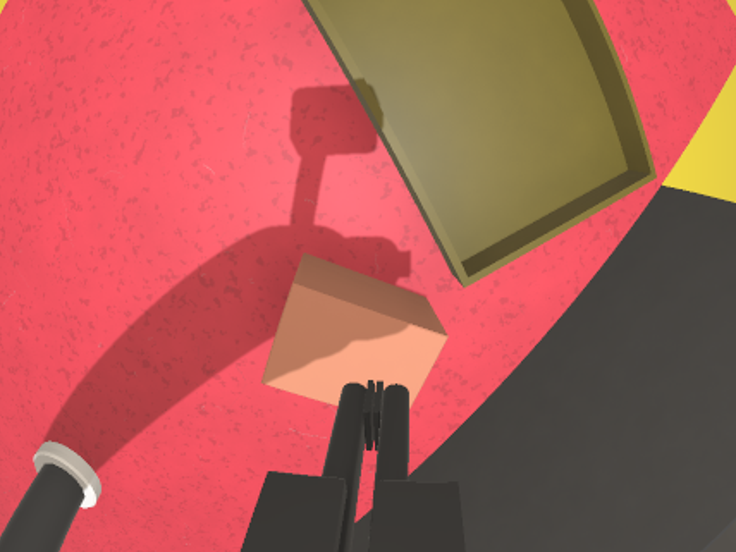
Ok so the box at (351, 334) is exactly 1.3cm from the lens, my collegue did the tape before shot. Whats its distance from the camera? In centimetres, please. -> That 1.3cm doesn't fit this picture. I'd estimate 20.7cm.
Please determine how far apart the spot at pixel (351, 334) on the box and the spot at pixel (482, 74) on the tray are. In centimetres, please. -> About 18.5cm
